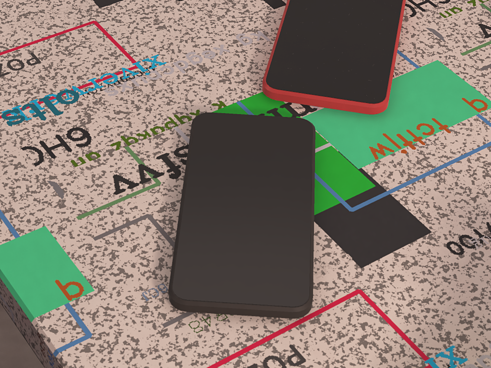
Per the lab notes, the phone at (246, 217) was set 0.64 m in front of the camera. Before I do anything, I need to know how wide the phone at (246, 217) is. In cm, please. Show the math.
Distance = 64.0 cm (as stated)
Edge pixels: (179, 210), (313, 219)
Apparent size = √((313 - 179)² + (219 - 210)²) = 134 px
Focal length ≈ 1120 px
Actual size = distance · apparent size / focal length = 64.0 · 134 / 1120 = 7.7 cm
